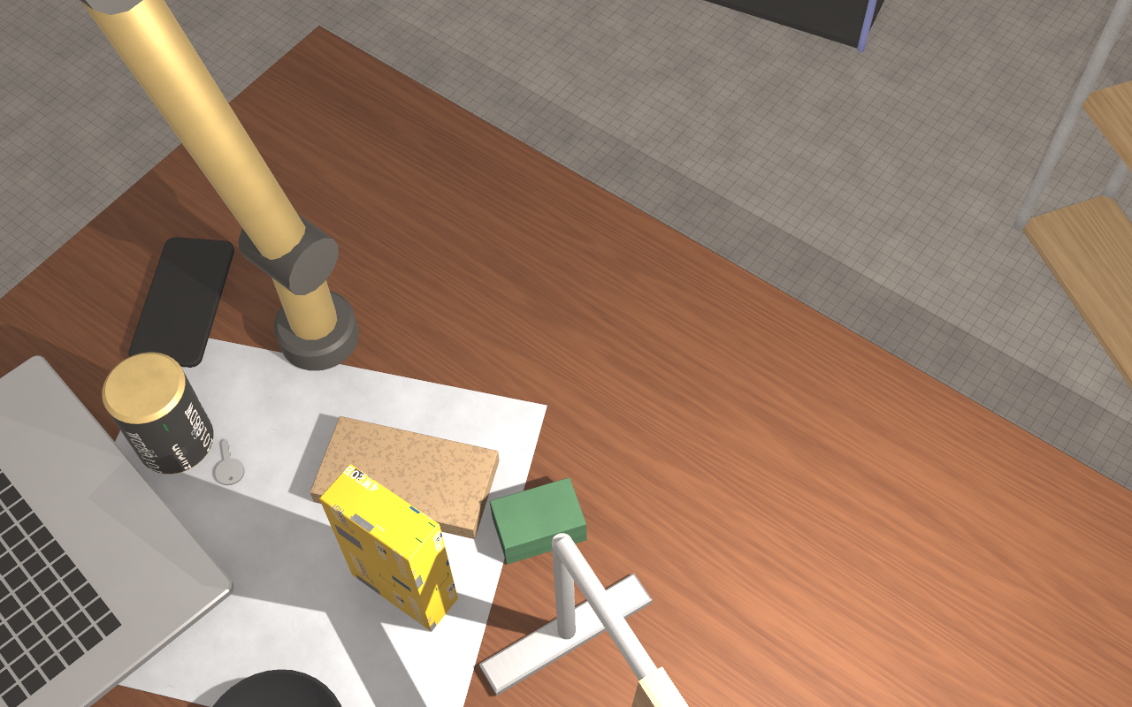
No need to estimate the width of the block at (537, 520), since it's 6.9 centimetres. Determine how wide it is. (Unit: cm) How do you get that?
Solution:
True size: about 6.9 cm (your figure)
No estimate is needed, so the answer is 6.9 cm.
